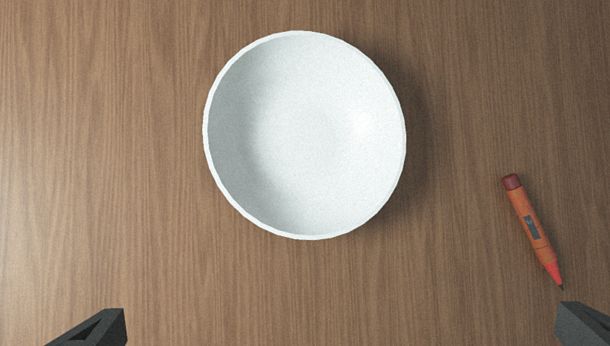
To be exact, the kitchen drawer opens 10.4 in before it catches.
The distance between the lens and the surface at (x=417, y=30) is 15.3 in.
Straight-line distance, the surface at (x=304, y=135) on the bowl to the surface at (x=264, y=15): 4 in.
